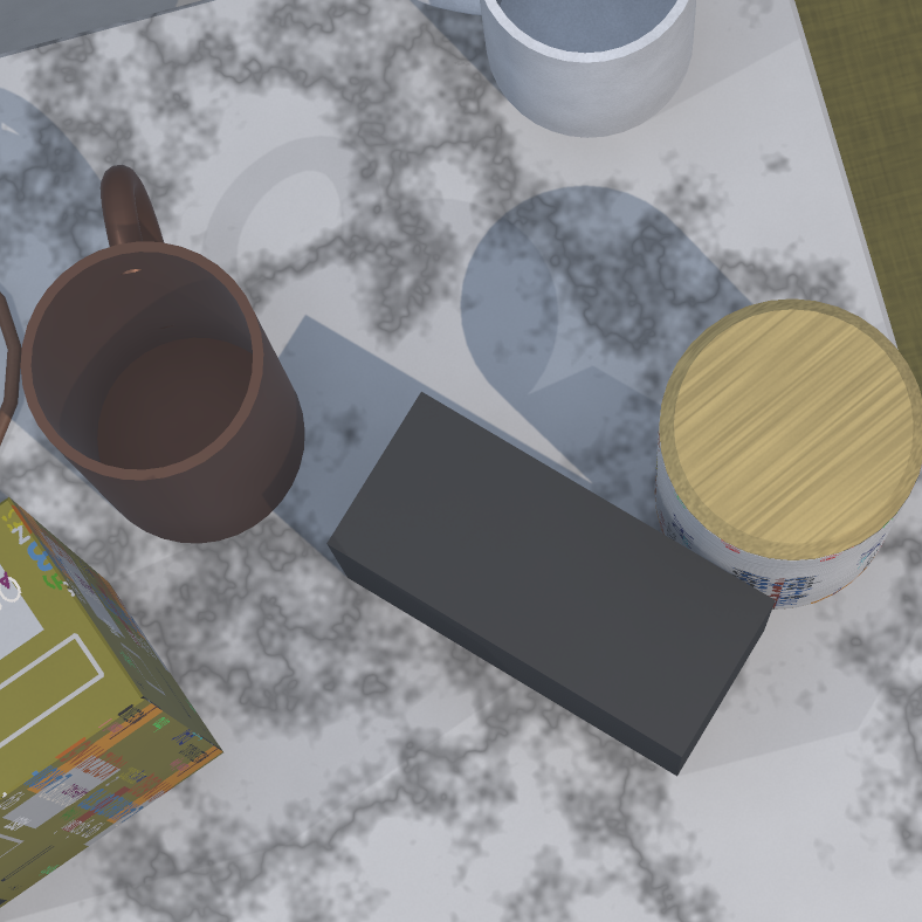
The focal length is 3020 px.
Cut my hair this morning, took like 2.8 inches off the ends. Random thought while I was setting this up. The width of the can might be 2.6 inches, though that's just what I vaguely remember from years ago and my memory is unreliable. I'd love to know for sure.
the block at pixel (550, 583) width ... 2.4 inches
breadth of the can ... 2.9 inches
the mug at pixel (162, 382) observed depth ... 37.7 inches
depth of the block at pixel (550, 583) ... 34.4 inches
